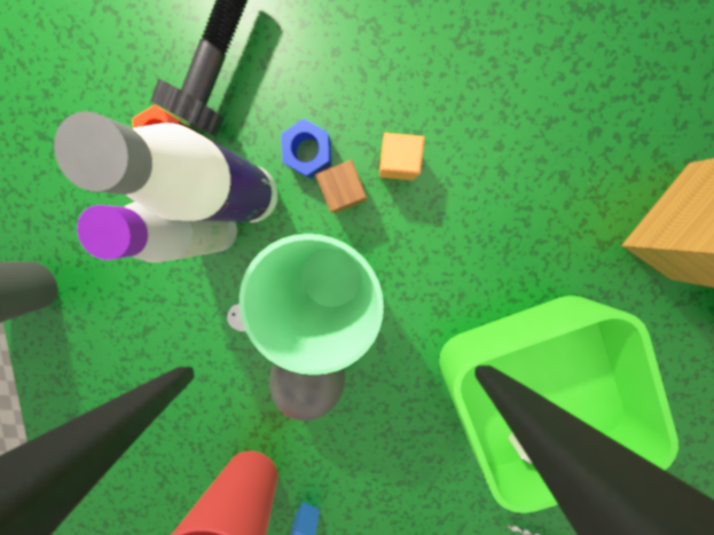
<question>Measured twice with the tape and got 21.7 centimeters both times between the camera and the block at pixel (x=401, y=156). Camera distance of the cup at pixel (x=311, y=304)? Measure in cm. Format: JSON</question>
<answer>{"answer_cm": 26.2}</answer>
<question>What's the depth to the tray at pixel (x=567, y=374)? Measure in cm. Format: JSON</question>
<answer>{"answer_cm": 27.1}</answer>
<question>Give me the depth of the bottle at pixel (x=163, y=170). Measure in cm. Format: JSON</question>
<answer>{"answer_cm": 13.2}</answer>
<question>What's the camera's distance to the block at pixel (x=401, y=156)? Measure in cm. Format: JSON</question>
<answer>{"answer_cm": 21.7}</answer>
